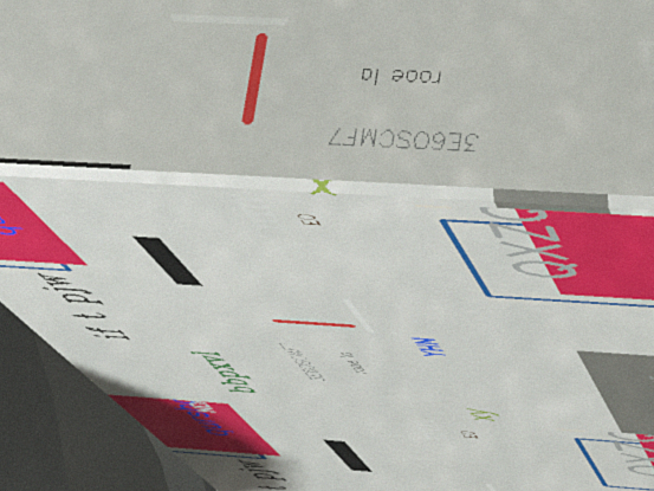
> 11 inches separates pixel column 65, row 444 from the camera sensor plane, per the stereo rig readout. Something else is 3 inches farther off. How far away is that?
14 inches
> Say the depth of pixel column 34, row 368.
9.9 inches
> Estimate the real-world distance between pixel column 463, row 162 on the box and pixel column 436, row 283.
0.7 inches
